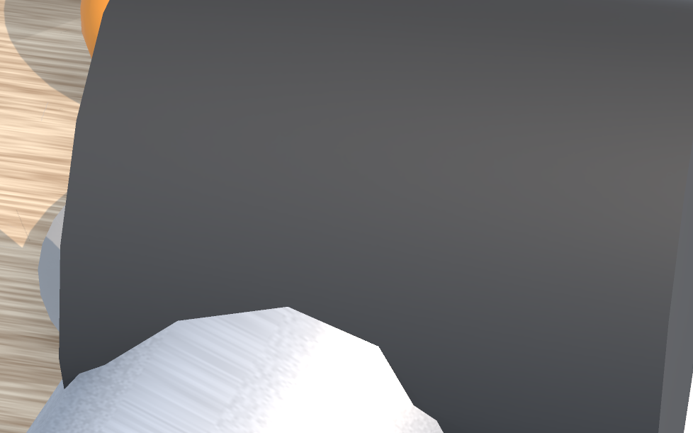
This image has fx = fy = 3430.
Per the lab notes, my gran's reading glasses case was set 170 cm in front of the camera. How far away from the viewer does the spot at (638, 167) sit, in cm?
53.9 cm

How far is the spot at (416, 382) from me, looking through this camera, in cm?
54.9 cm

